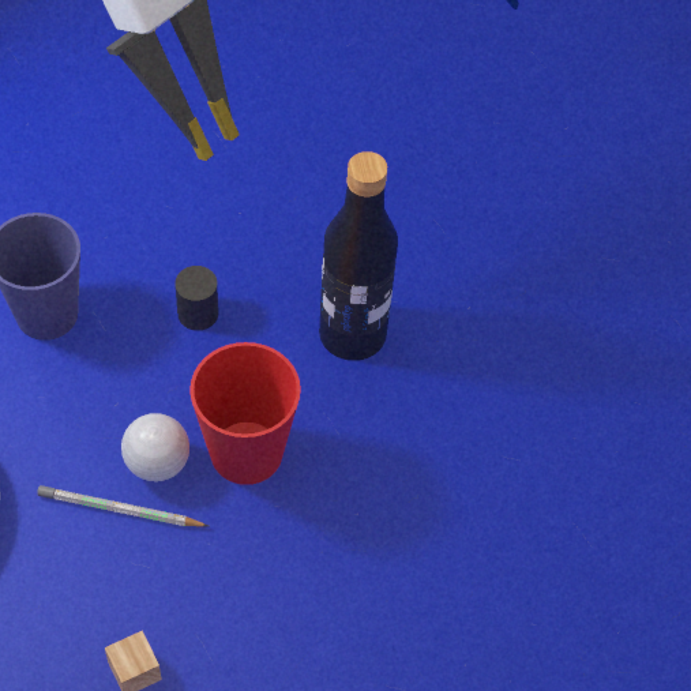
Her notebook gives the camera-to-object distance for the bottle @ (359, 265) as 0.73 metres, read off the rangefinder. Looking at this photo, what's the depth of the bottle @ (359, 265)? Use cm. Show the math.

Distance = 73.0 cm (given)
No estimate is needed, so the answer is 73.0 cm.
